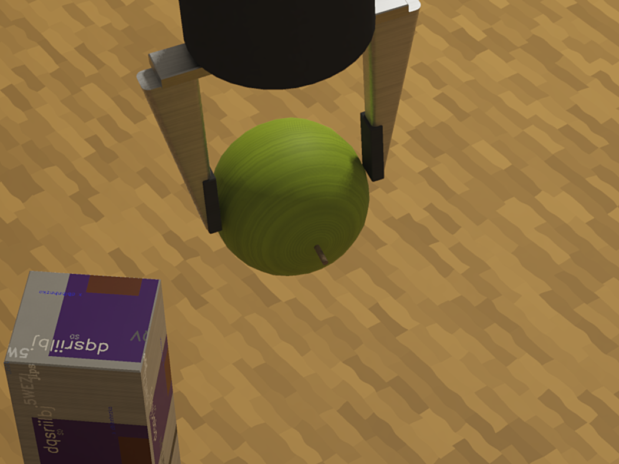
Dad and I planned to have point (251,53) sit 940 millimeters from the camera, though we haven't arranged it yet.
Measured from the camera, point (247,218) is 815 millimeters away.
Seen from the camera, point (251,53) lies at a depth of 726 millimeters.
